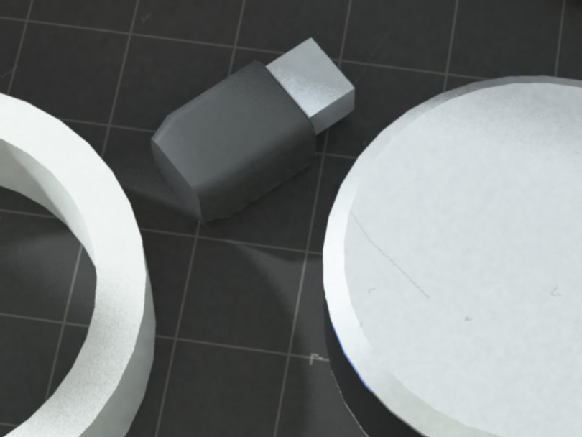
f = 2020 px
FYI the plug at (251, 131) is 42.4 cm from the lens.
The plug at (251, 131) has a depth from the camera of 42.4 cm.
